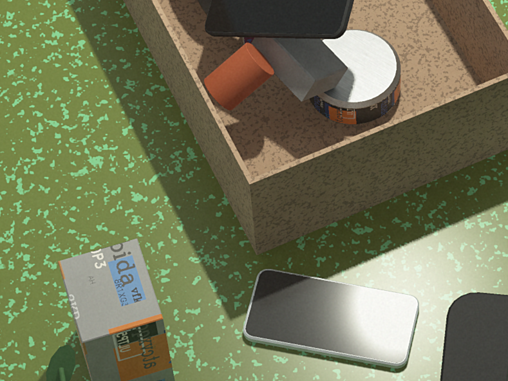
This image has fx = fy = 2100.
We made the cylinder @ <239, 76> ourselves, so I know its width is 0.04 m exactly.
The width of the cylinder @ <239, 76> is 0.04 m.
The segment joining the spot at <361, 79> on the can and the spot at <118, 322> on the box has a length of 0.4 m.
